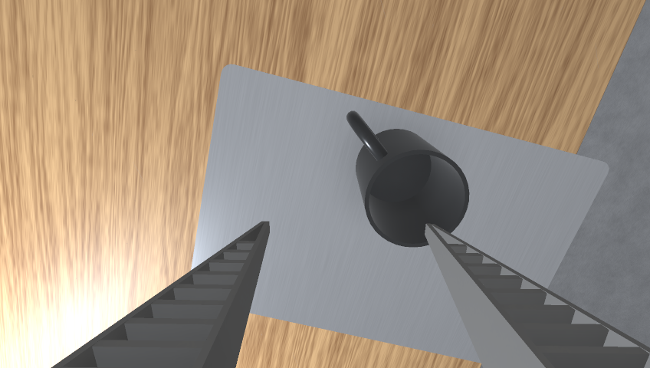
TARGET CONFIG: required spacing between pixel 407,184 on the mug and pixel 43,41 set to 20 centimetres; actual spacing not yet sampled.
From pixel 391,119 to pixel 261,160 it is 13 centimetres.
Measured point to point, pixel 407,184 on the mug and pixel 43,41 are 34 centimetres apart.
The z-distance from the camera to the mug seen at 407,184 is 33 centimetres.
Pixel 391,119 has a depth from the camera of 32 centimetres.
